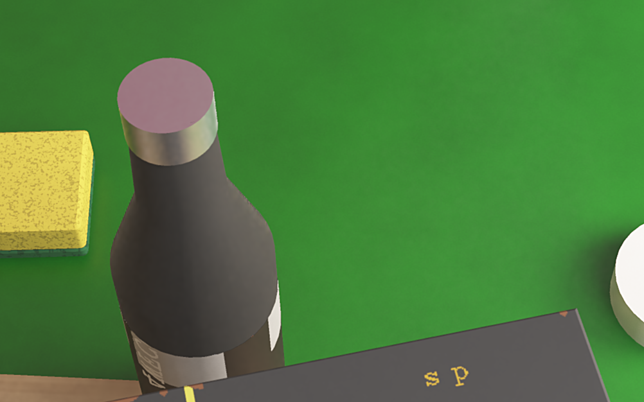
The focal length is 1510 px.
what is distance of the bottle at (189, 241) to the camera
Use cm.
around 50.9 centimeters

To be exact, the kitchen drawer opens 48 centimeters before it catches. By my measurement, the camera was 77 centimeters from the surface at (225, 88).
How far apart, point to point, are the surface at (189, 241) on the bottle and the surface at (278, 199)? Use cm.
around 22.2 centimeters

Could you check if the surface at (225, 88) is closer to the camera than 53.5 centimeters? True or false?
false

